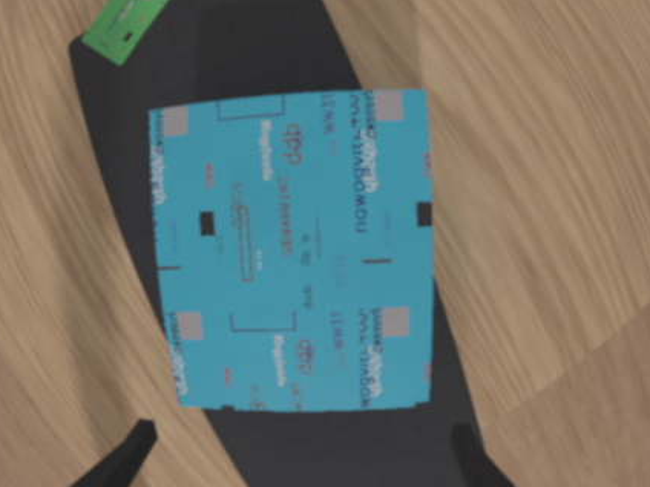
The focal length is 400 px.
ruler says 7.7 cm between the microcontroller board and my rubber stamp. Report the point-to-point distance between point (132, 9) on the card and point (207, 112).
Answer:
15.9 cm
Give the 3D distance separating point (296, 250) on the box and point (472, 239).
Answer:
13.6 cm
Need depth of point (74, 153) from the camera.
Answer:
27.1 cm
